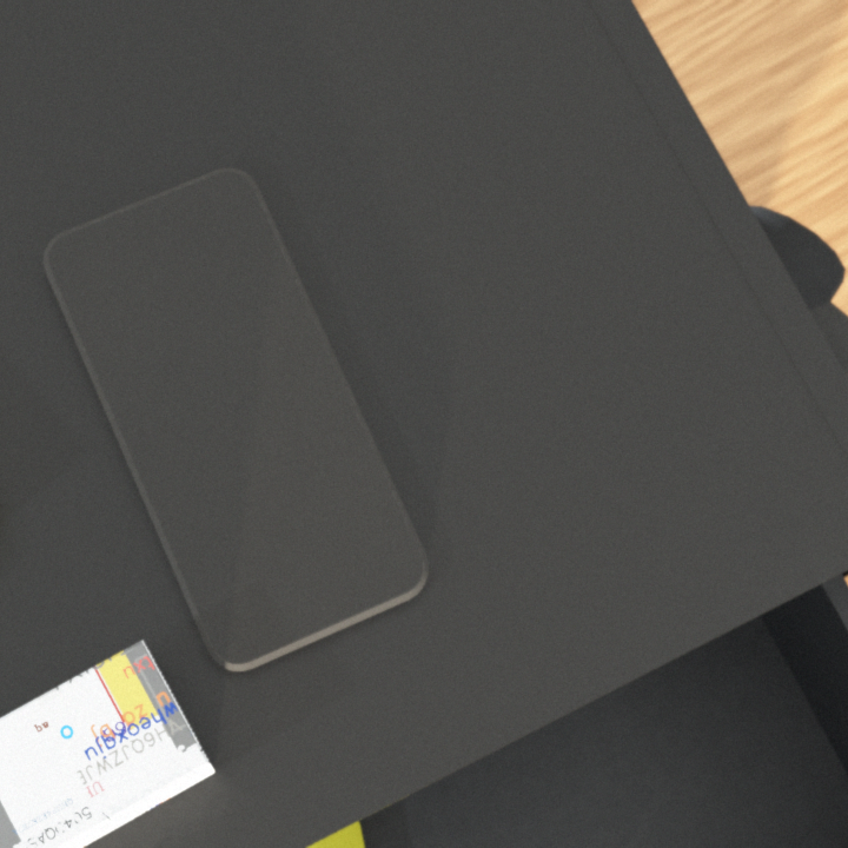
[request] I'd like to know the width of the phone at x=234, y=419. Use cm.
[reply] 7.6 centimetres
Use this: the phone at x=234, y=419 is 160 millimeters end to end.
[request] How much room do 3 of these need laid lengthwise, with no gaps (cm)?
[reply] 48 centimetres
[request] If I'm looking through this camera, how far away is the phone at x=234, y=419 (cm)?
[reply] 65.6 centimetres
